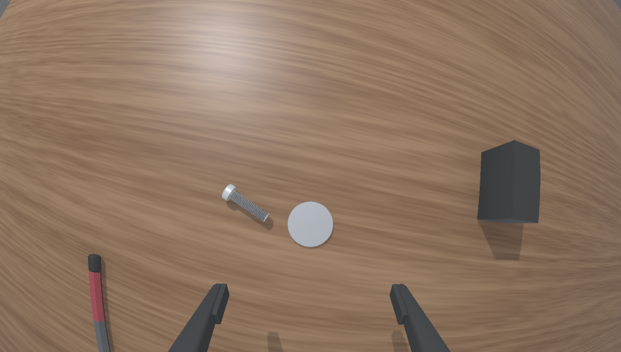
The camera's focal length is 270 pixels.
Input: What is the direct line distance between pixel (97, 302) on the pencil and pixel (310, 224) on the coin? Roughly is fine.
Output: ~15cm
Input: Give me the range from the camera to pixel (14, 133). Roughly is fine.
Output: ~14cm
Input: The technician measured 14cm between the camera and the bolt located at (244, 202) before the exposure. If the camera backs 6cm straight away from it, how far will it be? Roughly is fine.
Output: 20cm
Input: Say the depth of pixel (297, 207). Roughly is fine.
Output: ~15cm
